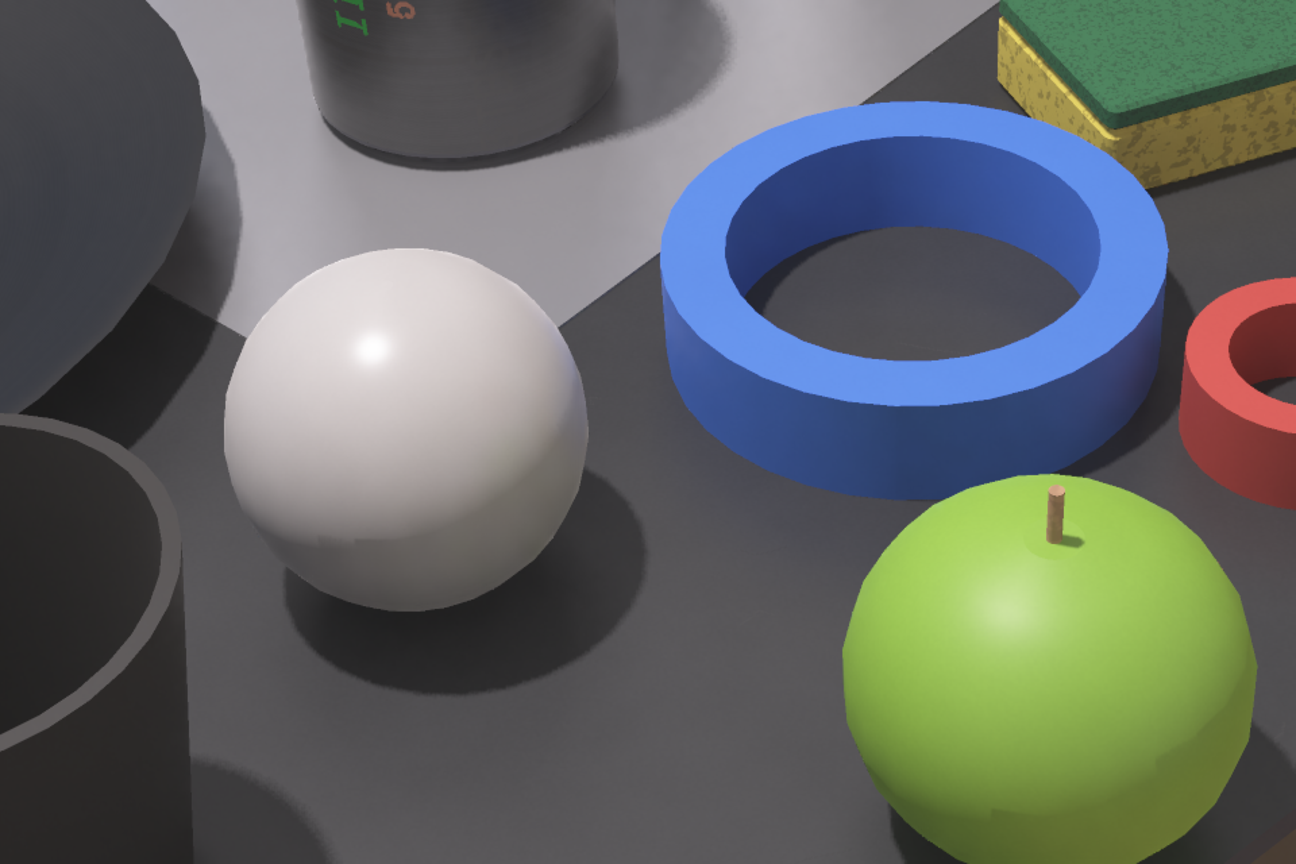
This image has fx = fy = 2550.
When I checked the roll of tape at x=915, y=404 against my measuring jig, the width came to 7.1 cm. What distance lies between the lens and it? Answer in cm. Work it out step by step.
True span ≈ 7.1 cm (your figure)
Endpoints: (663, 300), (1163, 300)
Apparent span = 1163 - 663 = 500 px
Depth = focal length × true span / apparent span = 2550 × 7.1 / 500 = 36.2 cm
